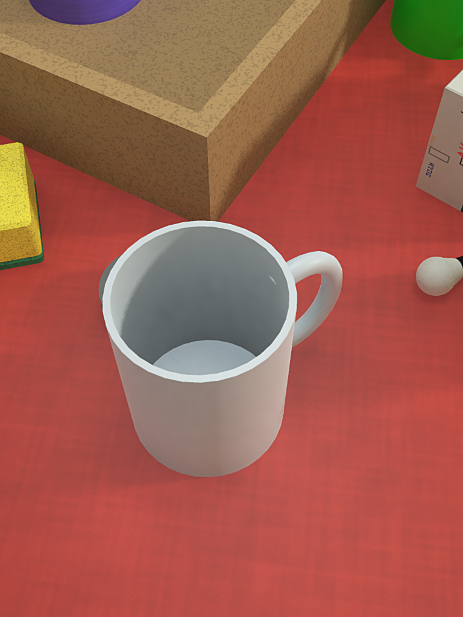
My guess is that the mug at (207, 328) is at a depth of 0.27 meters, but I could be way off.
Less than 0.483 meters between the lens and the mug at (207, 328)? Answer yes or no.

yes

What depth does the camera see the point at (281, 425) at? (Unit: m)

Roughly 0.373 meters from the viewpoint.

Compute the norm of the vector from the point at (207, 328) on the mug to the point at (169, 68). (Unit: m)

I'd say 0.222 meters.

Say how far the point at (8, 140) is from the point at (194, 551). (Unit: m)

About 0.293 meters.

